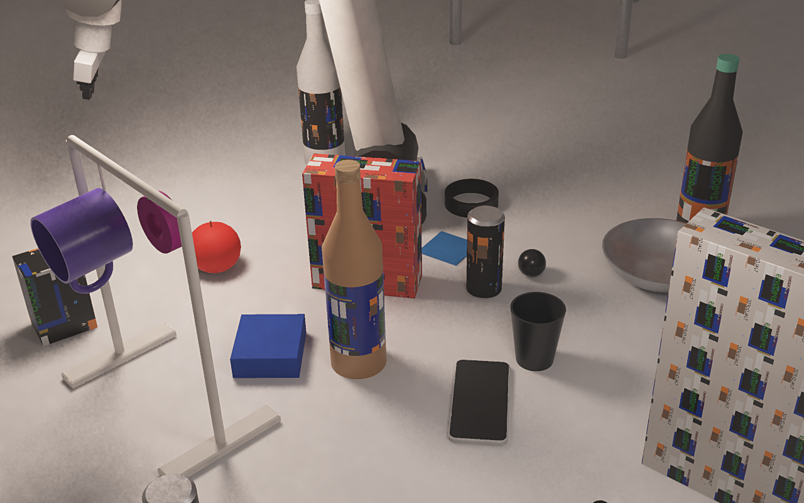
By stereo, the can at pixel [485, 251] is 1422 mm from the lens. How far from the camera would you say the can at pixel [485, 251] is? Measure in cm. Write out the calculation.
Distance from the camera ≈ 142.2 cm (as stated)
So the depth is 142.2 cm.
